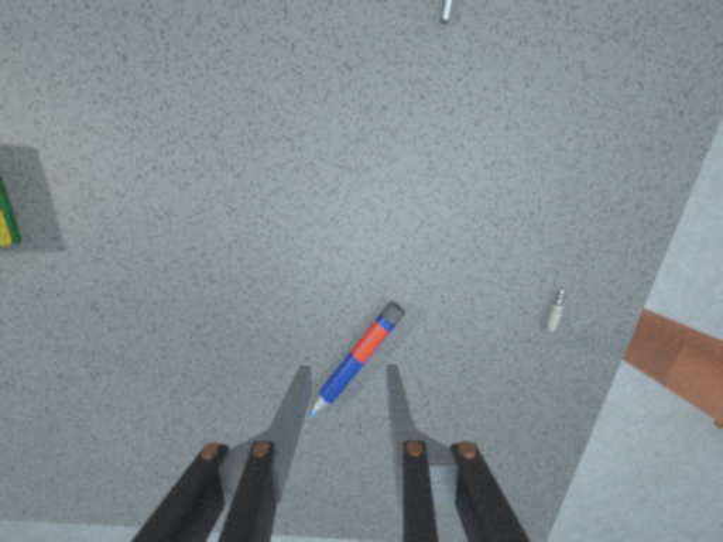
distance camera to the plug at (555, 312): 24.5 centimeters.
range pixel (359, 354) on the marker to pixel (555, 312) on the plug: 16.9 centimeters.
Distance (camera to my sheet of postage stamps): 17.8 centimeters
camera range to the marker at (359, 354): 24.2 centimeters.
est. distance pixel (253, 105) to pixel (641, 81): 27.5 centimeters.
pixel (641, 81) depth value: 20.6 centimeters.
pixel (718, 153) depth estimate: 106.3 centimeters.
